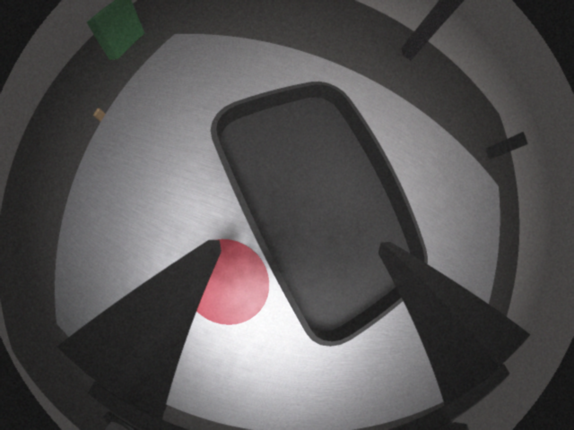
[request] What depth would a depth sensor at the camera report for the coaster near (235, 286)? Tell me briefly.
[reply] 16.7 centimeters or so.
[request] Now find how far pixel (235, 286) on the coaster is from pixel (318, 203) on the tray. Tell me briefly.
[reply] My estimate is 11.3 centimeters.
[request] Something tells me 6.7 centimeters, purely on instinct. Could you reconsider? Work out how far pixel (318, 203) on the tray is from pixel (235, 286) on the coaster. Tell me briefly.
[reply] roughly 11.3 centimeters
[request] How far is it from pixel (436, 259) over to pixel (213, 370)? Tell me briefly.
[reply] Around 31.5 centimeters, point to point.
